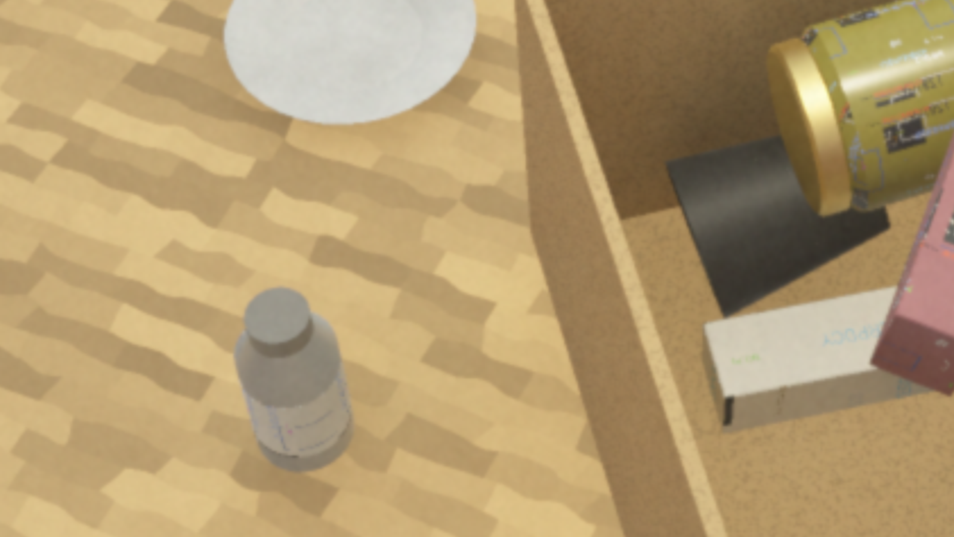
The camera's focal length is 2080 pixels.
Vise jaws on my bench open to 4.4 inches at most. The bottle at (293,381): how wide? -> 1.8 inches wide.
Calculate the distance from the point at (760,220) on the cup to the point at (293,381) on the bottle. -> Close to 9 inches.
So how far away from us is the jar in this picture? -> Maybe 35.8 inches.
